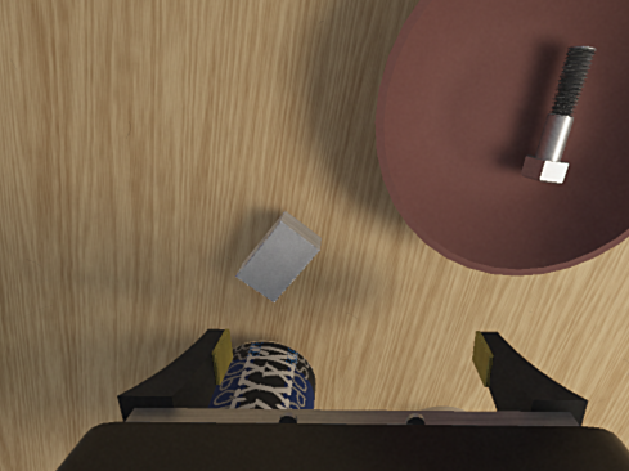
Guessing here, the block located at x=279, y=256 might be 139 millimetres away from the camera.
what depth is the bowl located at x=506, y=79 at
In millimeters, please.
150
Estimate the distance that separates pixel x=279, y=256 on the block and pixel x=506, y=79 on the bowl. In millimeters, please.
118
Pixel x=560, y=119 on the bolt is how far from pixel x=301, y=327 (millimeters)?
149
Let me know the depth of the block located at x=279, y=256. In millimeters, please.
170
